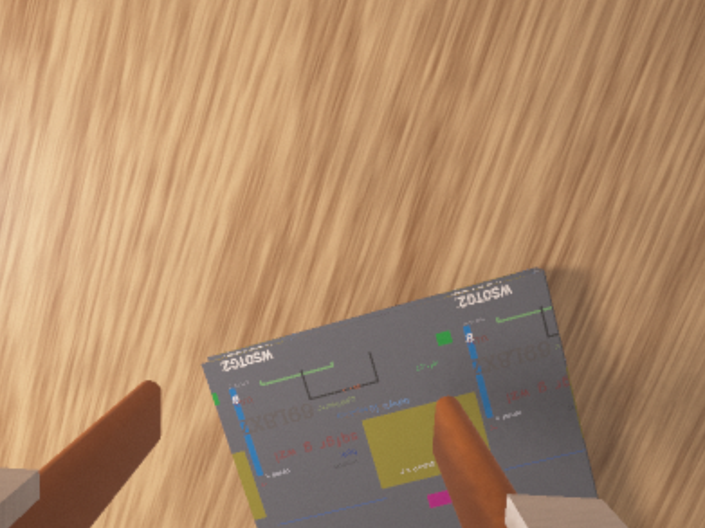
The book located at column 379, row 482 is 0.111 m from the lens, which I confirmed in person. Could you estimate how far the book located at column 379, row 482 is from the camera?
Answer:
Based on your figure, 0.111 m.
